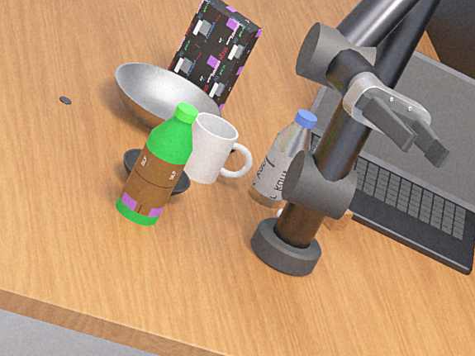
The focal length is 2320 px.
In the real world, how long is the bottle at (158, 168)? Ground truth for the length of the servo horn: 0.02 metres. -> Around 0.18 metres long.
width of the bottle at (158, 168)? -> Somewhere near 0.06 metres.
